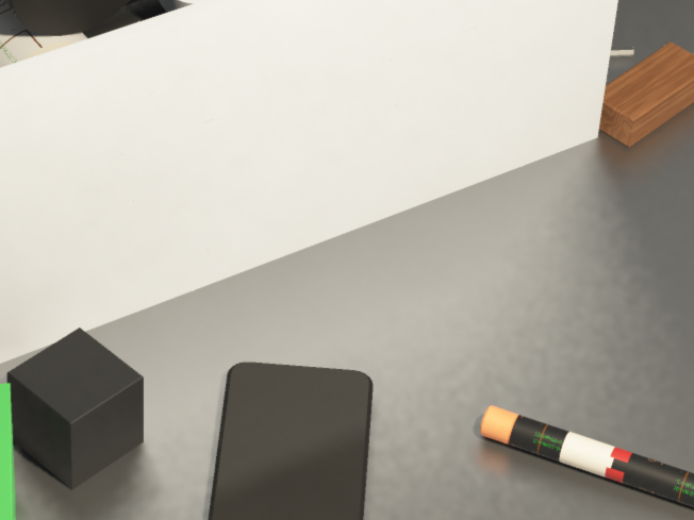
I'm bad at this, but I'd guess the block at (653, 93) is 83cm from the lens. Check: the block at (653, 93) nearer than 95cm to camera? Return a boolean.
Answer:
False
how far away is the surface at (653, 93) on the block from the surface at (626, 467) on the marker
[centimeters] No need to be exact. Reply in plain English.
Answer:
Just about 26cm.
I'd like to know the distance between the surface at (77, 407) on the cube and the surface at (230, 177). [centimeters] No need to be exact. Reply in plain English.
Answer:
Straight line: 15cm.
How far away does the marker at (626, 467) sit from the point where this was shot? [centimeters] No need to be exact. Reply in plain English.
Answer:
Estimated at 120cm.
